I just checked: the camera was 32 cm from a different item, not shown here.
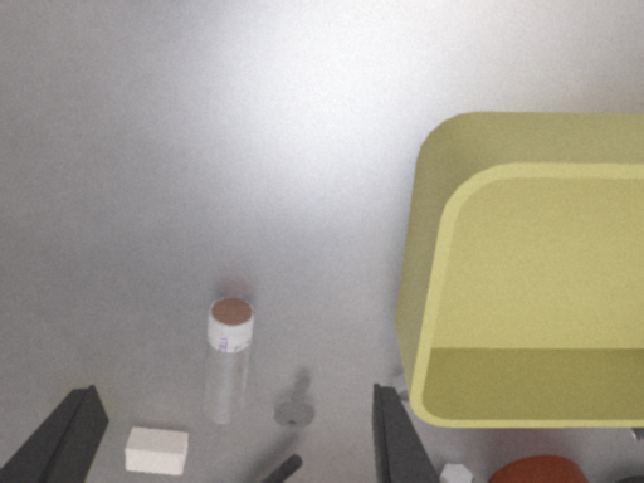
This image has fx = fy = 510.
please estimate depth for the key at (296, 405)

28.6 cm.

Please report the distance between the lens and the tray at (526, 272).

23.7 cm.

